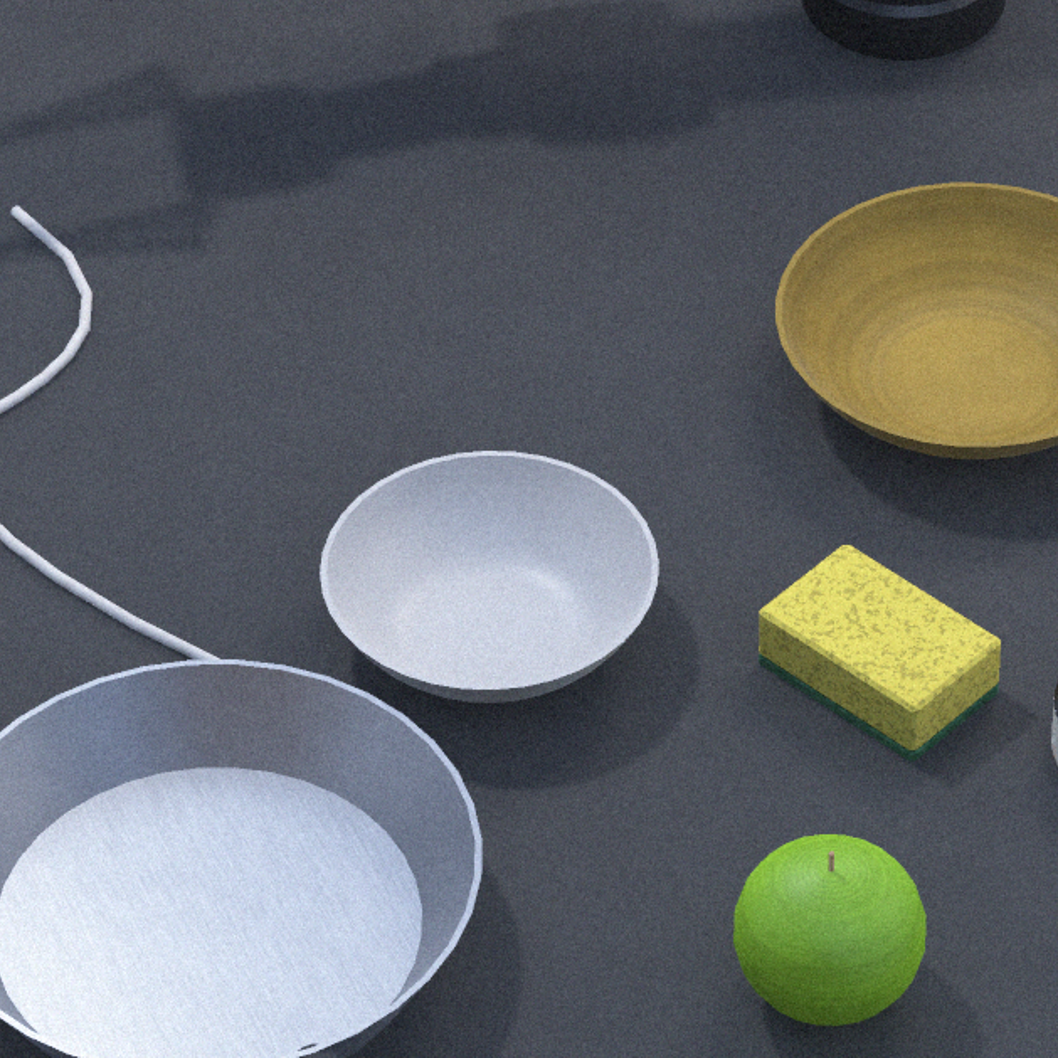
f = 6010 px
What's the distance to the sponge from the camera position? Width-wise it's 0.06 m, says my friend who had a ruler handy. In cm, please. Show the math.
Actual size = 6.0 cm (your figure)
Edges: (838, 713), (919, 589)
Size in pixels = √((919 − 838)² + (713 − 589)²) = 148 px
Depth = focal length × actual size ÷ size in pixels = 6010 × 6.0 ÷ 148 = 243.6 cm
